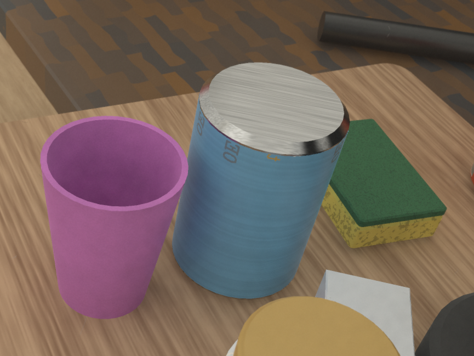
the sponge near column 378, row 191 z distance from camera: 17.8 inches.
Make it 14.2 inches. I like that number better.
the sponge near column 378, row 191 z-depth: 17.8 inches.
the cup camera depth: 13.3 inches.
